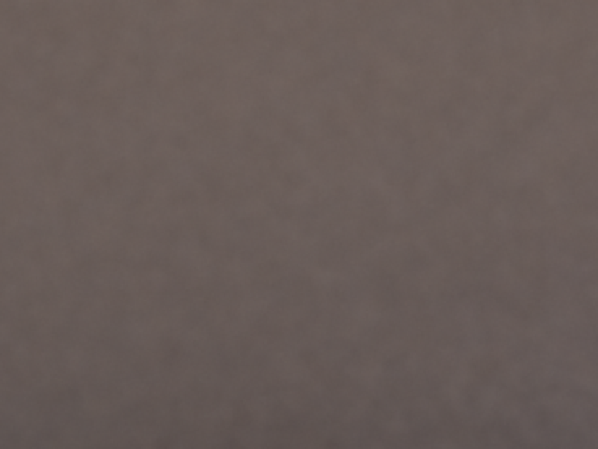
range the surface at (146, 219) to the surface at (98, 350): 2.8 centimeters
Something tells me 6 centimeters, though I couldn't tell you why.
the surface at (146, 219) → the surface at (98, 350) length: 2.8 centimeters
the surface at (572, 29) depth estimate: 22.8 centimeters
